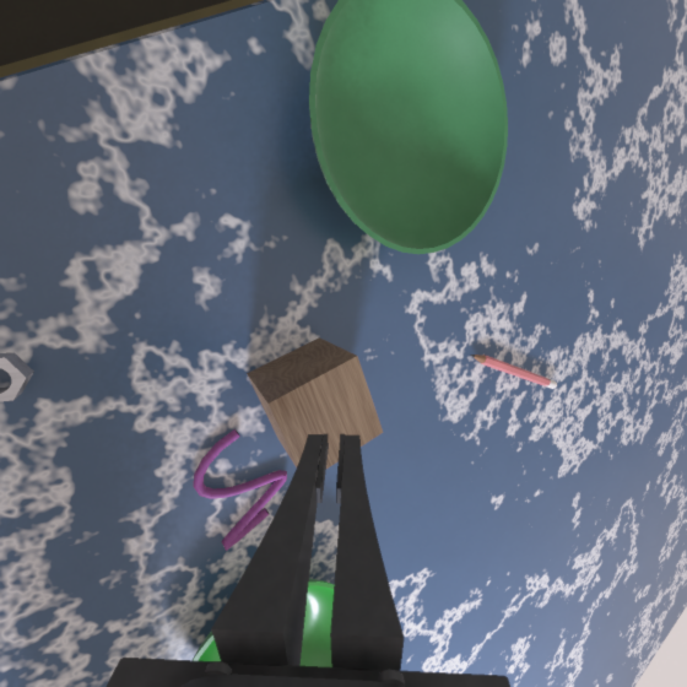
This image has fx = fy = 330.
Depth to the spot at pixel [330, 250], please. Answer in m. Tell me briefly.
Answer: Roughly 0.209 metres.
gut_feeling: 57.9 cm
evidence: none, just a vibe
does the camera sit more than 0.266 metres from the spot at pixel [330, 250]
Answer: nope
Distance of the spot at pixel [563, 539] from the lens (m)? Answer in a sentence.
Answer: Its depth is about 0.436 metres.
